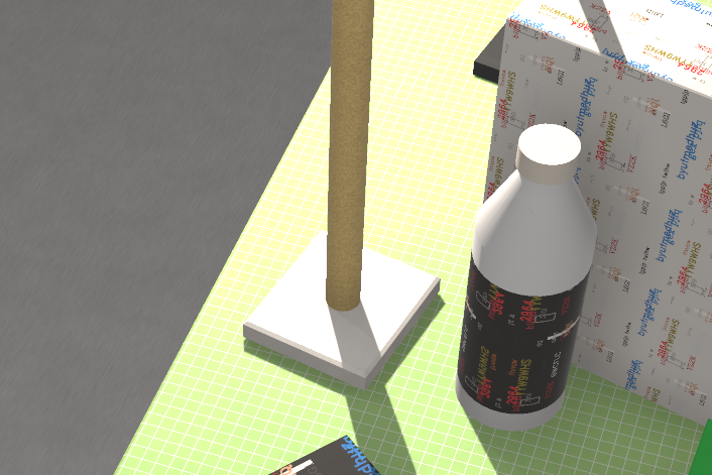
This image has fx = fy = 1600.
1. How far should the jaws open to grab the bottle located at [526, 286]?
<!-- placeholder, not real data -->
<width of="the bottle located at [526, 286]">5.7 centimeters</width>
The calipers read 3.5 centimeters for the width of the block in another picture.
about 6.1 centimeters
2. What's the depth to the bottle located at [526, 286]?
about 80.8 centimeters
